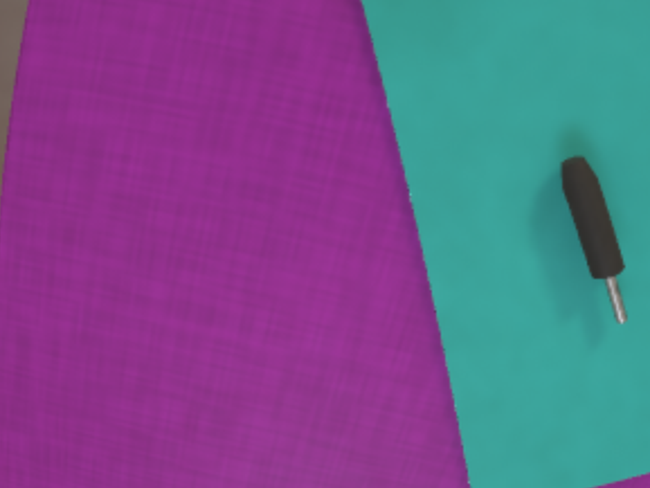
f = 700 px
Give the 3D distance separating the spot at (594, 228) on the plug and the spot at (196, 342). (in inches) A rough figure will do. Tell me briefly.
Looks like 5 inches.
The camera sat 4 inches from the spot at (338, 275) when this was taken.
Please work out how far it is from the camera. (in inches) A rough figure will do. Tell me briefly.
4 inches, as you mentioned.
